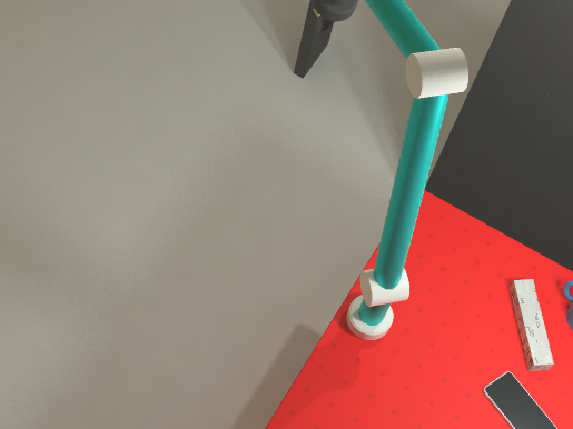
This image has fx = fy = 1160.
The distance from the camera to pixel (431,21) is 3.7 m.
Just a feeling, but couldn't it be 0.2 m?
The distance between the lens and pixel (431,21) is 3.7 m.
